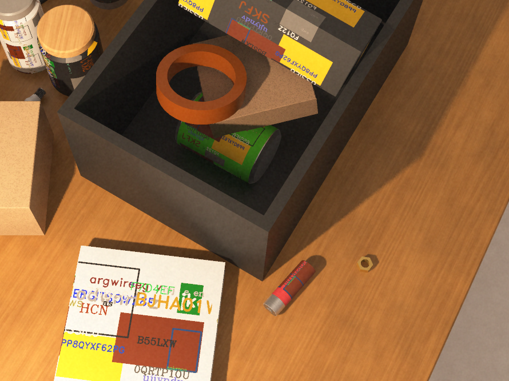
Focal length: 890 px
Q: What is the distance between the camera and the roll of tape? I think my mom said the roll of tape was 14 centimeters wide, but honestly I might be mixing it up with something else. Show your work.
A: Real size ≈ 9.9 cm
Endpoints: (156, 84), (246, 84)
Size in the image = 246 - 156 = 90 px
Depth = focal length · real size / size in the image = 890 · 9.9 / 90 = 97.9 cm
